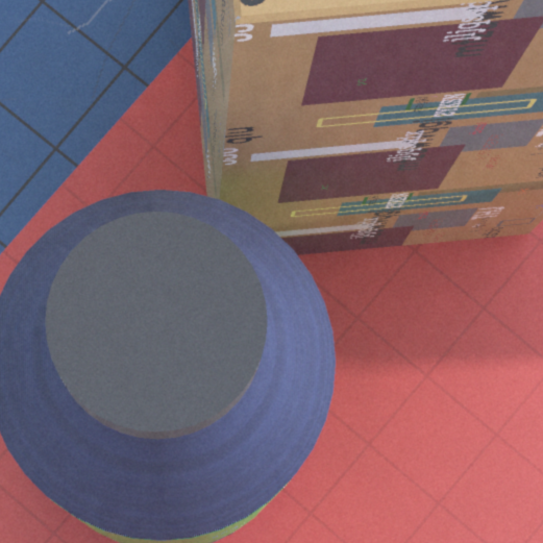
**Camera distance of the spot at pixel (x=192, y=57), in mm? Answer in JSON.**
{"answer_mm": 438}

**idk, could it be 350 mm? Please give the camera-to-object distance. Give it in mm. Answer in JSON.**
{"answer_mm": 438}

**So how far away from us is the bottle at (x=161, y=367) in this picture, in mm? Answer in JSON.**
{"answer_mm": 267}

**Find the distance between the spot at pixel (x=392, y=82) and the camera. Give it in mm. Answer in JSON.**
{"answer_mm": 288}

